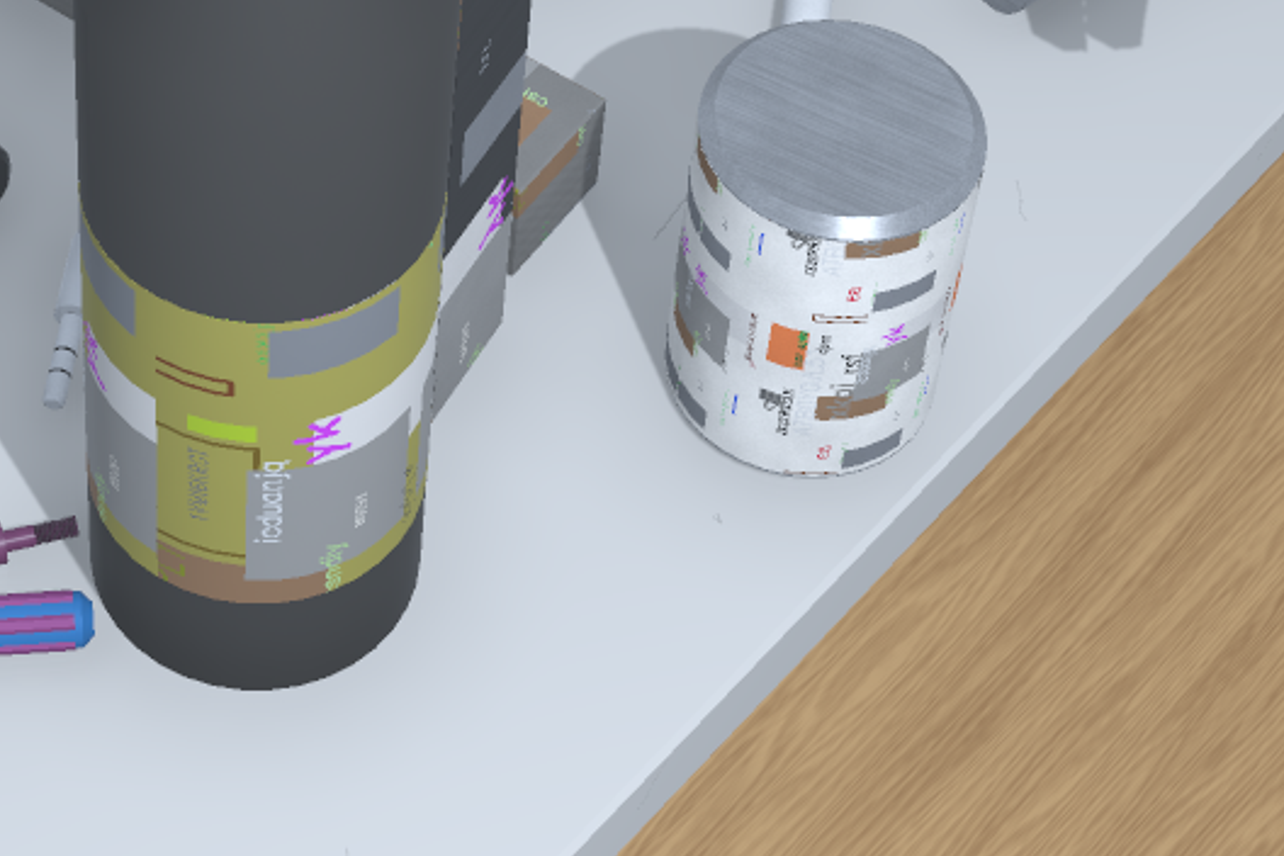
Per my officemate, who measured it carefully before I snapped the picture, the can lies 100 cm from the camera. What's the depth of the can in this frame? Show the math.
Distance from the camera ≈ 100.0 cm (your figure)
Answer: 100.0 cm
